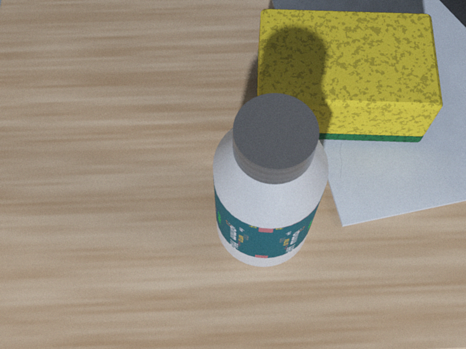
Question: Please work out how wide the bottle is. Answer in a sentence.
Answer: The width across the bottle works out to 43 millimetres.

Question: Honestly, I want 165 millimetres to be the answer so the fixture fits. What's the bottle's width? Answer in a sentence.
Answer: The bottle has a width of 43 millimetres.

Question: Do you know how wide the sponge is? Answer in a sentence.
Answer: The sponge measures 86 millimetres across.

